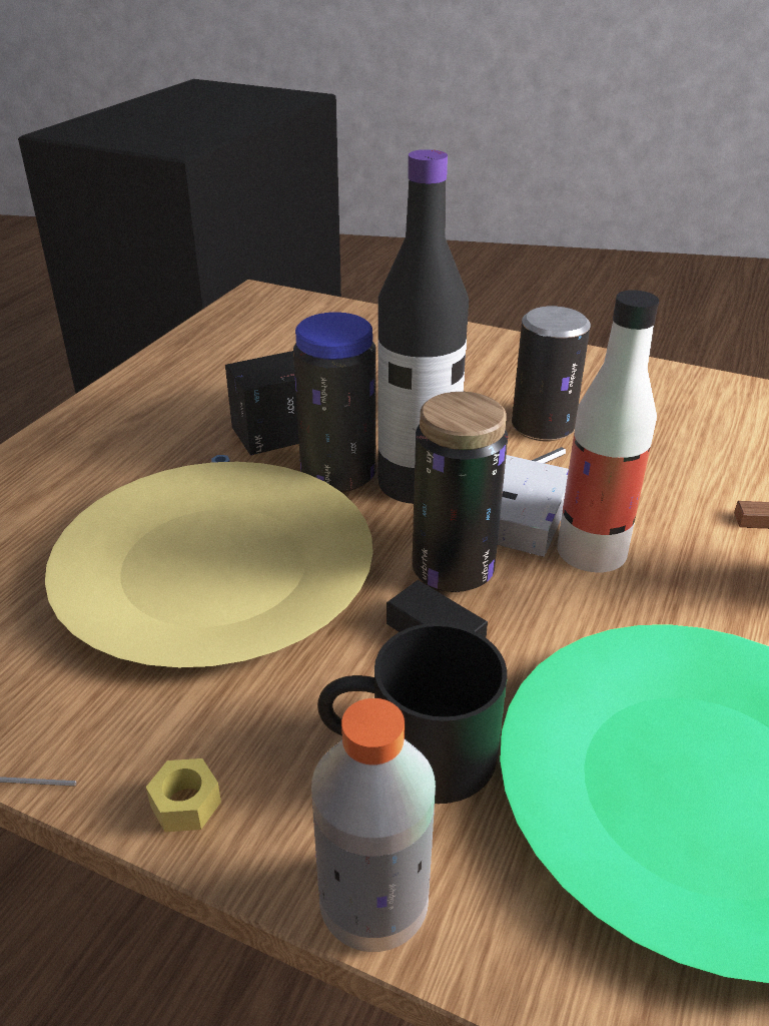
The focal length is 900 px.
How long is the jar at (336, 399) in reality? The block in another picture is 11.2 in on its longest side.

Around 6.2 in, longest side.

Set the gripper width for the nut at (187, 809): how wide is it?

1.6 in or so.

